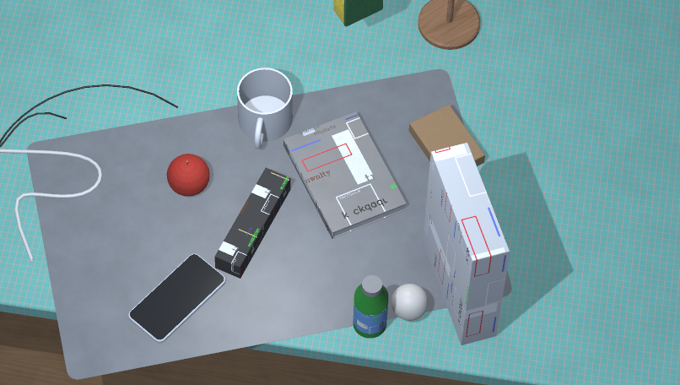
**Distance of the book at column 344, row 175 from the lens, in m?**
It's about 3.65 m away.

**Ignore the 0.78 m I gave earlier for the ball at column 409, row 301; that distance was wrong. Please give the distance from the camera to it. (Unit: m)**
Close to 3.5 m.

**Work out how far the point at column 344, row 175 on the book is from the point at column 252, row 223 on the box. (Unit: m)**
Approximately 0.17 m.

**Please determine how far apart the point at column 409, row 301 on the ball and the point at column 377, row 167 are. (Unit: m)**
They're about 0.26 m apart.

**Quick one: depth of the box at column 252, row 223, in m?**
The depth is 3.58 m.

